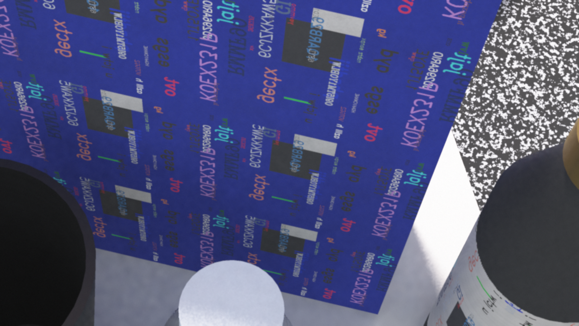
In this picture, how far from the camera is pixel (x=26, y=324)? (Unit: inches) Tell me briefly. That's 16.4 inches.
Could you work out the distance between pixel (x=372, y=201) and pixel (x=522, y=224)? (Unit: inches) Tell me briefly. Somewhere around 2.3 inches.
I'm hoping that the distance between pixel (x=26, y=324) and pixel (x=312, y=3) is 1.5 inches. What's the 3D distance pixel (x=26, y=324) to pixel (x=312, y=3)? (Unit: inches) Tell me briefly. The distance is about 8.4 inches.
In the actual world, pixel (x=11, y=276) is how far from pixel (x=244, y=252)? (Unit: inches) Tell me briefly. That's roughly 3.5 inches.
